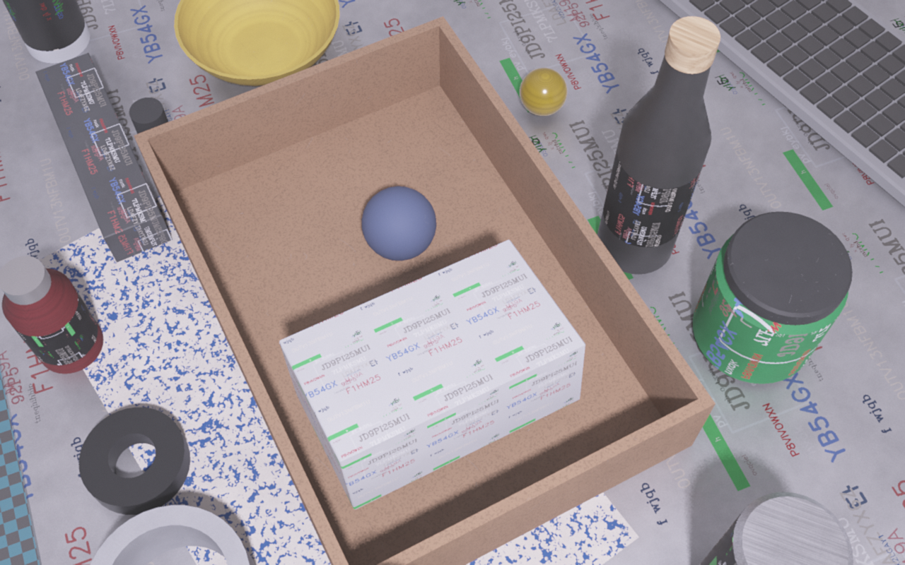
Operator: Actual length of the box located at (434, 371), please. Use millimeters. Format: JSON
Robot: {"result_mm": 168}
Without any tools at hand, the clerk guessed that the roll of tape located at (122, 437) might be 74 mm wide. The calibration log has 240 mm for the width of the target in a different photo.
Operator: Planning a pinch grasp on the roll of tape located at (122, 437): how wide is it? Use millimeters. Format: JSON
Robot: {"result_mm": 71}
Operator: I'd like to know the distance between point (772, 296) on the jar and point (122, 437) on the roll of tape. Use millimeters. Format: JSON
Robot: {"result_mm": 448}
